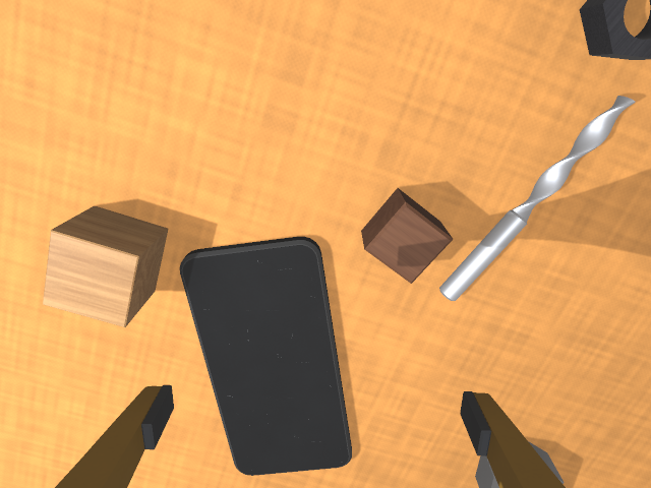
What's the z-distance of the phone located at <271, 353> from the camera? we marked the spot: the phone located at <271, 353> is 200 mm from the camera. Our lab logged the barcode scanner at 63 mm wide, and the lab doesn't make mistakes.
200 mm
